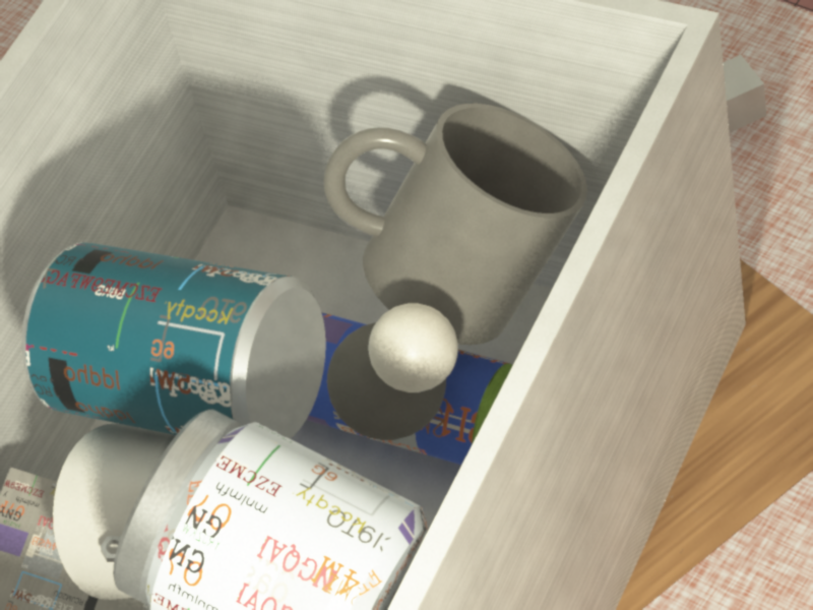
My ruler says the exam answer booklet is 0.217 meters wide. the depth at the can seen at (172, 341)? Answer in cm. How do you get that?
Real size ≈ 7.2 cm
Edges: (159, 431), (187, 259)
Apparent size = √((187 - 159)² + (431 - 259)²) = 174 px
Focal length ≈ 2510 px
Distance = focal length × real size / apparent size = 2510 × 7.2 / 174 = 103.9 cm
